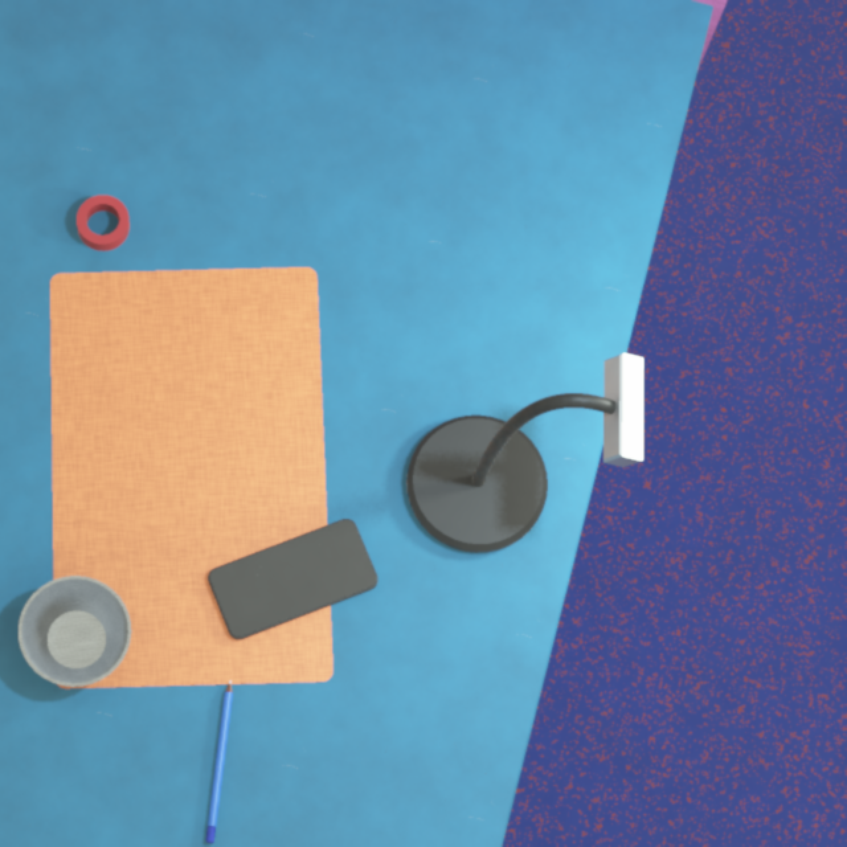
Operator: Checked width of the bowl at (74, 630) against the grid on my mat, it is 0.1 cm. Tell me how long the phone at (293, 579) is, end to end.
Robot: 0.15 m
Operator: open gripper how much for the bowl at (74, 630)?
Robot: It looks closer to 0.1 m, so I'd double-check that 0.1 cm.
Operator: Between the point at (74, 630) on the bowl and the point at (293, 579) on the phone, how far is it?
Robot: 0.21 m
